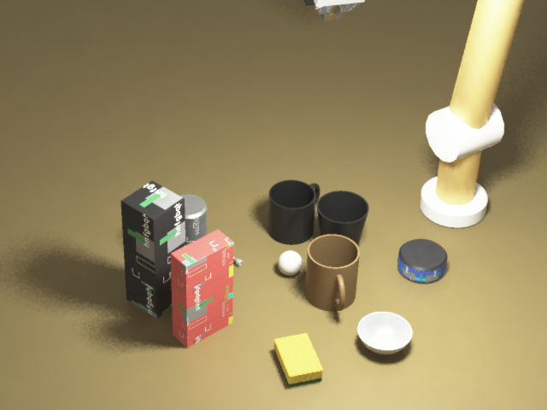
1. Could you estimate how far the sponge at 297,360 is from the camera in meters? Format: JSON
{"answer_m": 2.02}
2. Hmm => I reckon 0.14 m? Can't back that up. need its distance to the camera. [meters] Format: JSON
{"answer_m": 2.02}
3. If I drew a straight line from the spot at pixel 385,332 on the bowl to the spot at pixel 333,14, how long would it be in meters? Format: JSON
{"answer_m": 0.72}
